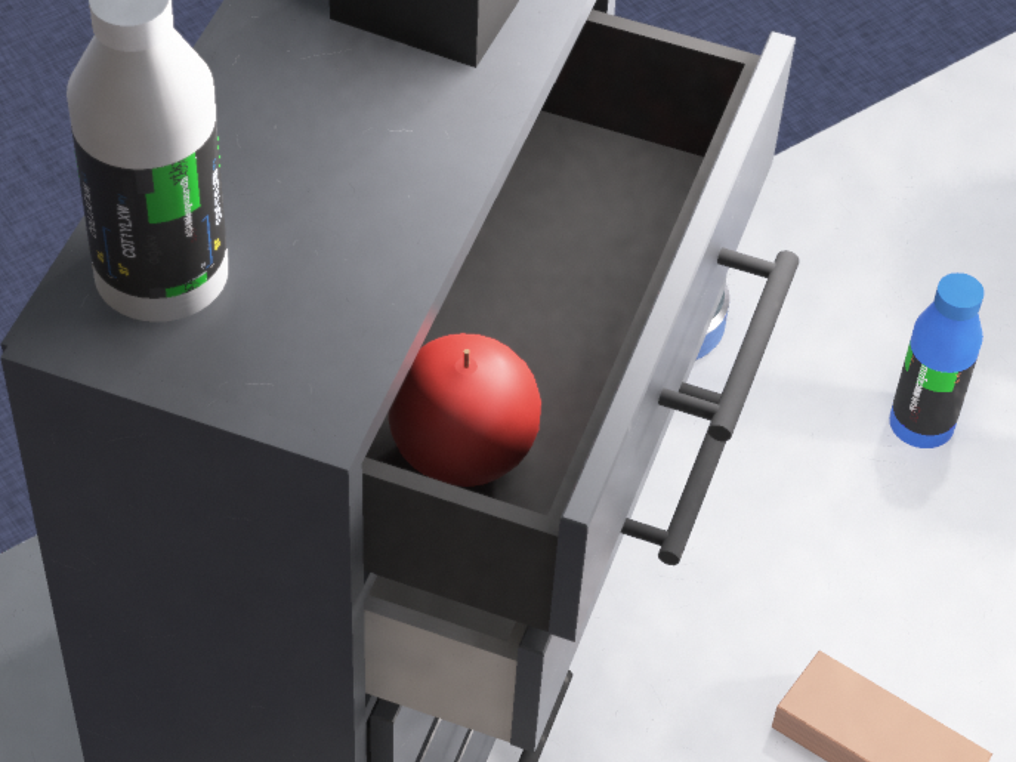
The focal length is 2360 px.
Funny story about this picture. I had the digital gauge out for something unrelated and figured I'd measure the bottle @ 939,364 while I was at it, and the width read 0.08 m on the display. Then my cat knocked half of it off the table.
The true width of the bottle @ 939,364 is 0.08 m.
